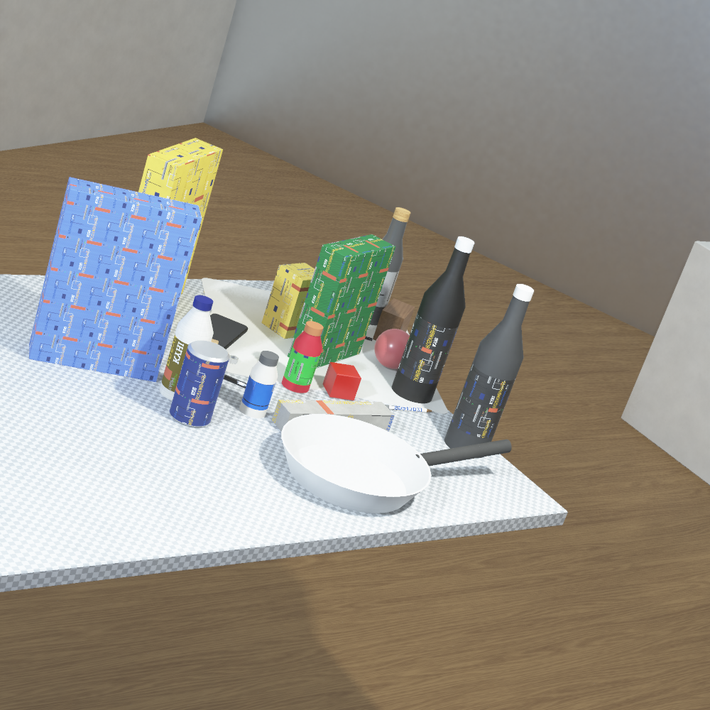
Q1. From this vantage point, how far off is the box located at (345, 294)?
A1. Roughly 2.6 m.

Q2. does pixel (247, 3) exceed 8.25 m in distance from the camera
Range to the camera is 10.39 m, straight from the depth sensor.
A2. Yes.

